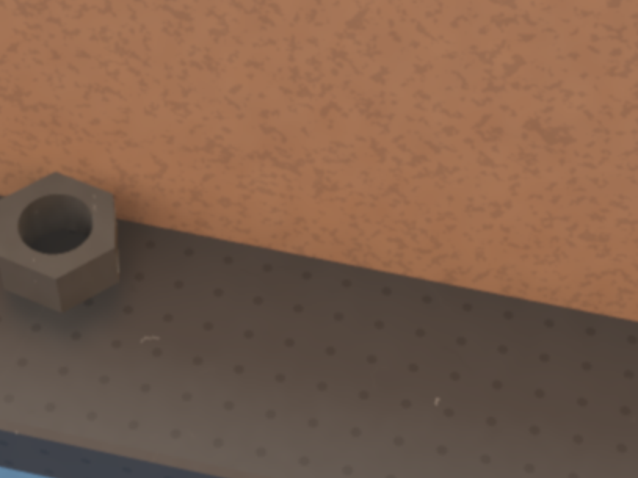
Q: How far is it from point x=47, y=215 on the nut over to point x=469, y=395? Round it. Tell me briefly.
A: Straight line: 13 centimeters.
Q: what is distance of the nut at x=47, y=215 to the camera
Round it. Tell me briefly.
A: 41 centimeters, roughly.
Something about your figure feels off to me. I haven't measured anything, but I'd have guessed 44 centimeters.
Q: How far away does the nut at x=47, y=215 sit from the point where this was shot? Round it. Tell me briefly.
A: Depth: 41 centimeters.
